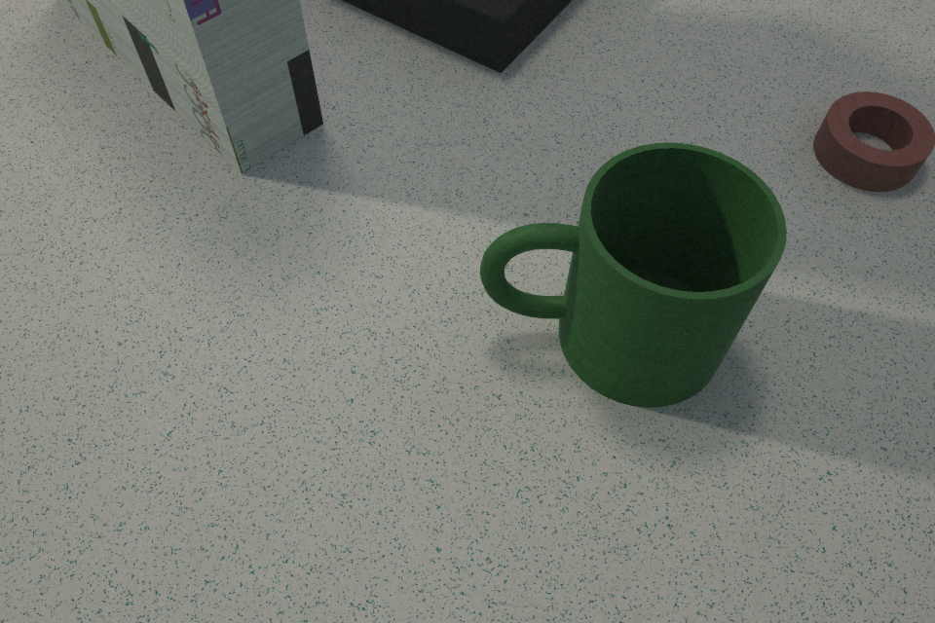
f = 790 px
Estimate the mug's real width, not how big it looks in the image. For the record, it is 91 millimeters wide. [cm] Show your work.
Real size: about 9.1 cm (given)
No estimate is needed, so the answer is 9.1 cm.
